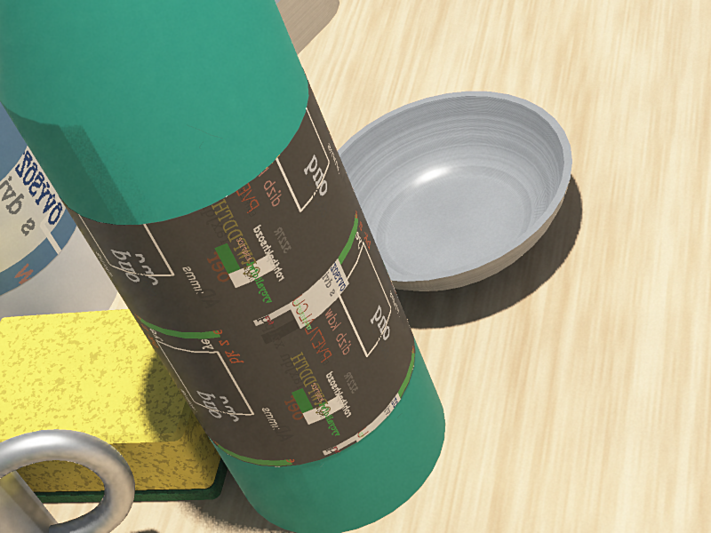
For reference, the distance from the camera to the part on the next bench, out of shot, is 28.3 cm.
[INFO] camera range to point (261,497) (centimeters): 45.8
